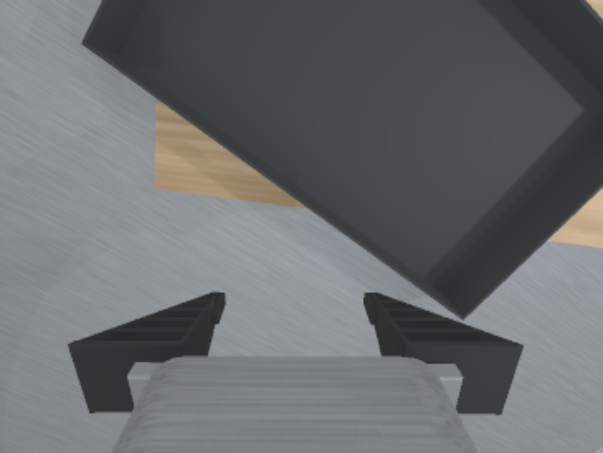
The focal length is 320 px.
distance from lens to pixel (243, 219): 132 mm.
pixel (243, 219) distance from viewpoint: 132 mm
